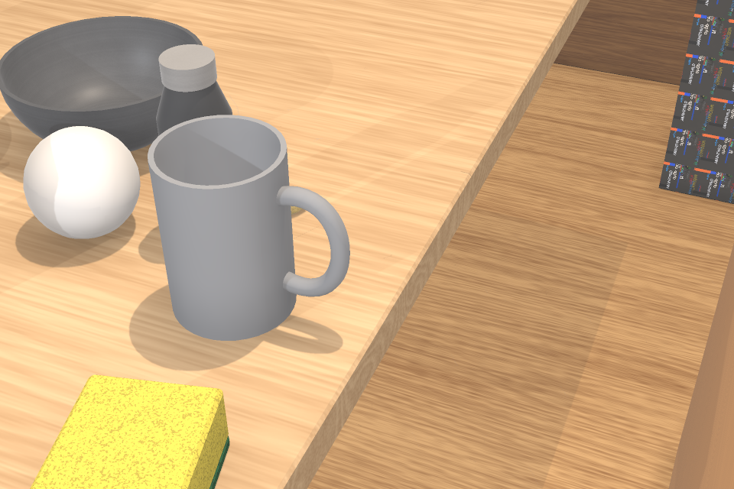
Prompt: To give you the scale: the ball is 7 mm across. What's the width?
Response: I think there's been a mix-up: it looks like 7 cm, not 7 mm.

